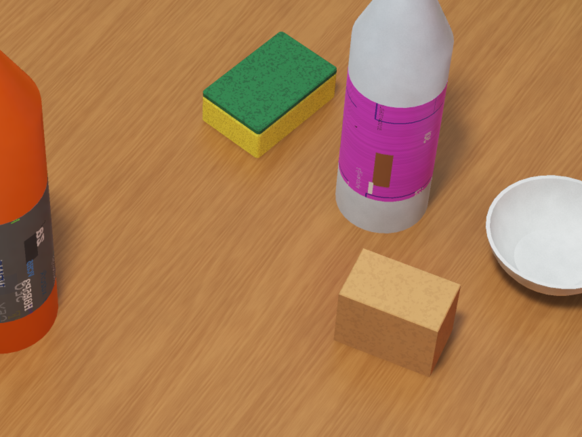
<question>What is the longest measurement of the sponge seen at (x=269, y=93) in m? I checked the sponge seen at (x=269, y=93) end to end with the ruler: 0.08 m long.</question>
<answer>0.08</answer>
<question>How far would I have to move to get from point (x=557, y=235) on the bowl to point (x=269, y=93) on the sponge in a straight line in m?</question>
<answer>0.2</answer>
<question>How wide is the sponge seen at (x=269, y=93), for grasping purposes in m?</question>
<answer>0.05</answer>
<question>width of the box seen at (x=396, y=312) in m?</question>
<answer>0.07</answer>
